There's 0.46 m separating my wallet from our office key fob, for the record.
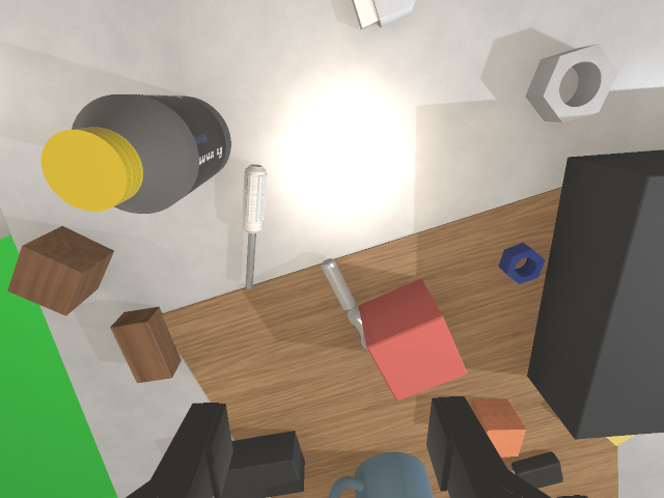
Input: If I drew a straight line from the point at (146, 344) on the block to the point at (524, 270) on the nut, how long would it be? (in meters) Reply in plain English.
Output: Around 0.299 m.
